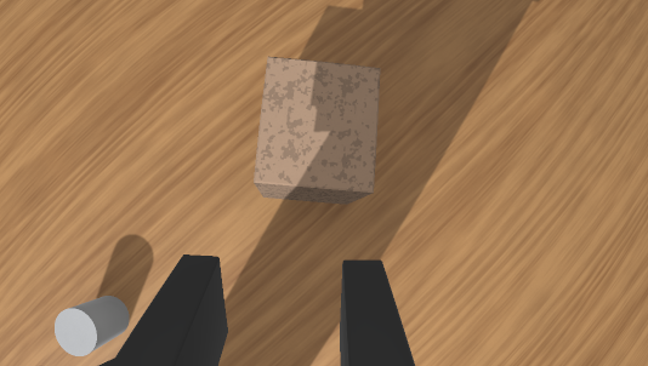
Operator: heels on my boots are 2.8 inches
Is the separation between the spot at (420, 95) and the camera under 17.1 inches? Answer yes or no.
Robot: Yes
